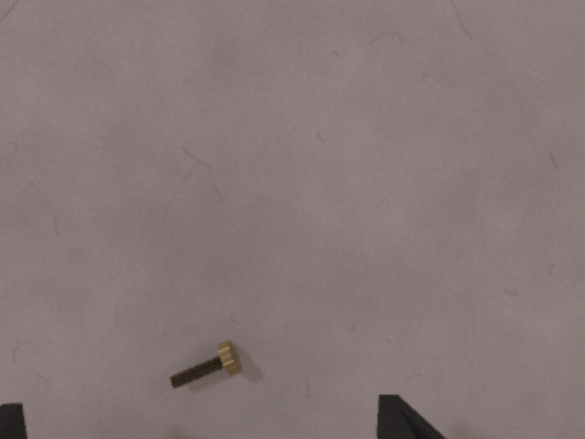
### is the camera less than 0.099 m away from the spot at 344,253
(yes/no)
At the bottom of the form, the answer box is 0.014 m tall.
no

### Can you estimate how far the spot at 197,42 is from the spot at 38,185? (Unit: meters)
roughly 0.057 m

